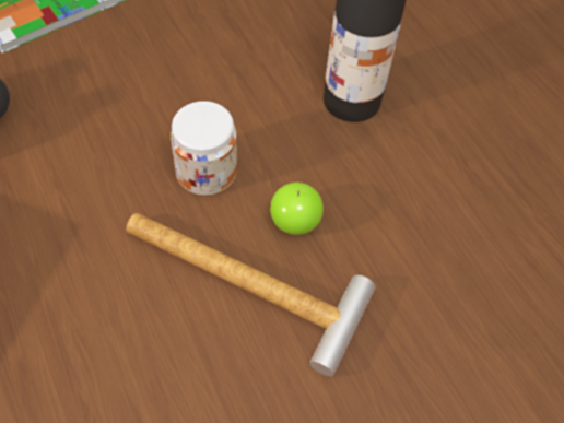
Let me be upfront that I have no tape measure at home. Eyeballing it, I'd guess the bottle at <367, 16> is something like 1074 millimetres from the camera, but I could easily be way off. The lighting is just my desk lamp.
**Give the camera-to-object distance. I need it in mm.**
776 millimetres

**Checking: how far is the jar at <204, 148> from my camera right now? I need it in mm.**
782 millimetres

